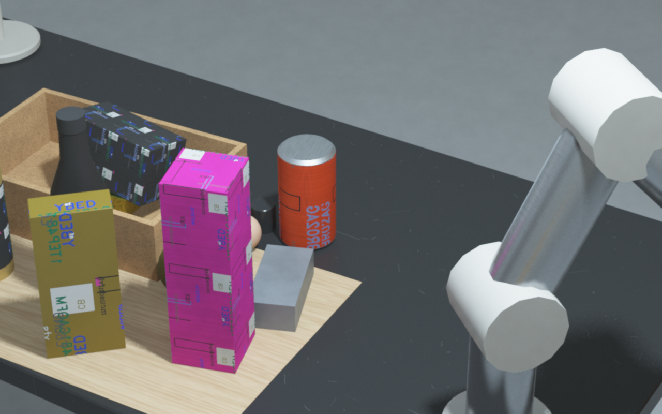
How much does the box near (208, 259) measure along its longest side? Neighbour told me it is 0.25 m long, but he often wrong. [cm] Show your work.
Distance ≈ 156.9 cm
Edges: (203, 151), (211, 369)
Size in the image = √((211 - 203)² + (369 - 151)²) = 218 px
Focal length ≈ 1550 px
Physical size = distance · size in the image / focal length = 156.9 · 218 / 1550 = 22.1 cm
